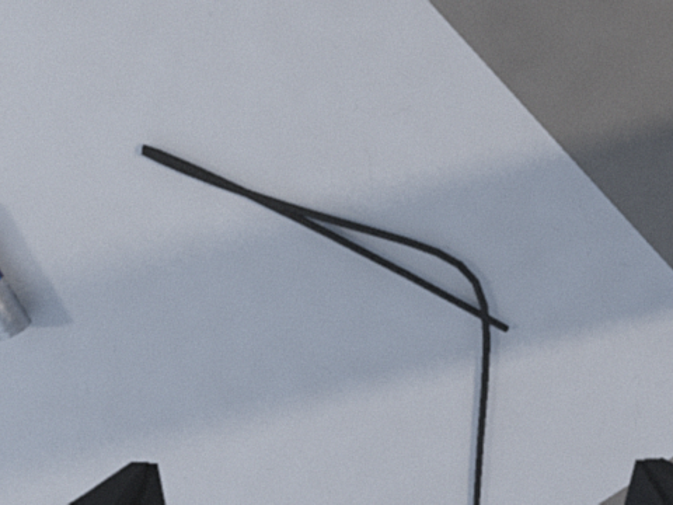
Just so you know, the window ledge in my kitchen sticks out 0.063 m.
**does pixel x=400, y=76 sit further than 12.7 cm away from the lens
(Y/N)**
Y.

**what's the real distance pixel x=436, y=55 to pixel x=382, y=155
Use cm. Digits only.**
3.7

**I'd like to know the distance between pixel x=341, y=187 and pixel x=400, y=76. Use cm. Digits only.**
4.3

